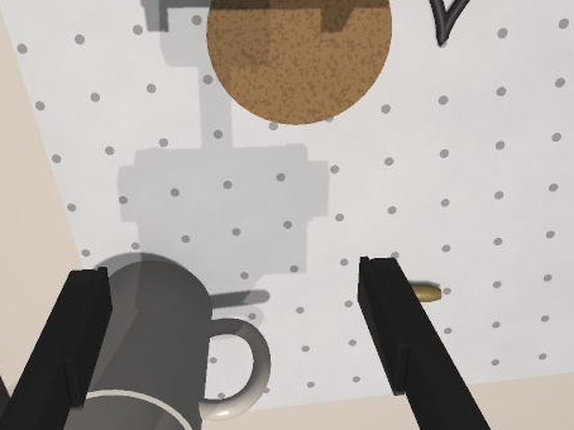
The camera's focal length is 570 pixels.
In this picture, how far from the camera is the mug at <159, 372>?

27.5 cm.

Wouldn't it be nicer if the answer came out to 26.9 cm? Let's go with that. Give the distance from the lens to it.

27.5 cm.

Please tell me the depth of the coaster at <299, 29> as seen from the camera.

29.8 cm.

